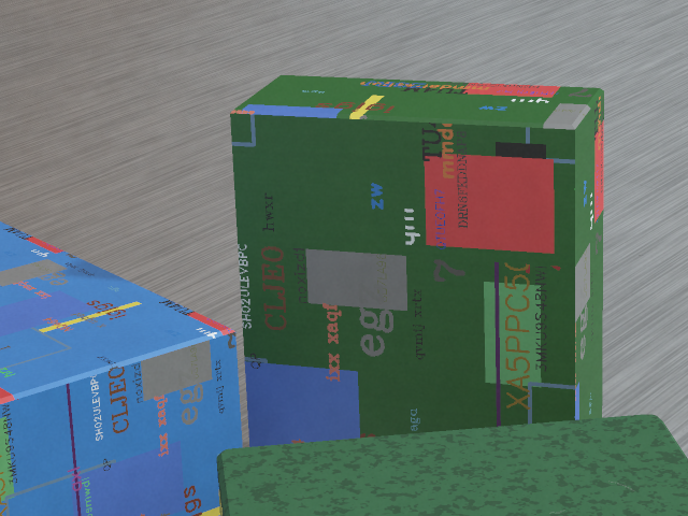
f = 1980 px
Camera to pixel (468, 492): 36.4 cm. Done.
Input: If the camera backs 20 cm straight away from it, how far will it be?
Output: 56.4 cm
